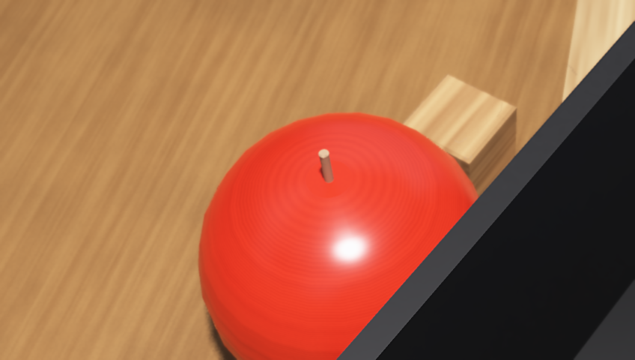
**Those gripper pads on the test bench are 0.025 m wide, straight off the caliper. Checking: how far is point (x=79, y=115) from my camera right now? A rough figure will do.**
0.38 m.

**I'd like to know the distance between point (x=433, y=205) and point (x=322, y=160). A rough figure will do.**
0.03 m.

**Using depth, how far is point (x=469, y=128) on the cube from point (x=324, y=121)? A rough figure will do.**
0.06 m.

